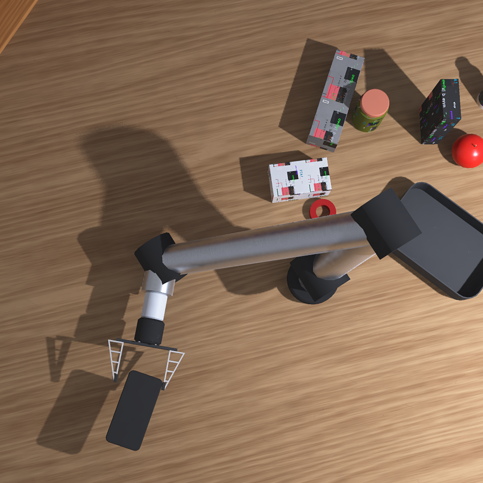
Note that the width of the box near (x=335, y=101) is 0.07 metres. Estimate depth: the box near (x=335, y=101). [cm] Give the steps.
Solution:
Actual size = 7.0 cm (your figure)
Edges: (321, 96), (349, 105)
Size in pixels = sqrt((349 - 321)^2 + (105 - 96)^2) = 29 px
Focal length ≈ 740 px
Depth = focal length * actual size / size in pixels = 740 * 7.0 / 29 = 178.6 cm
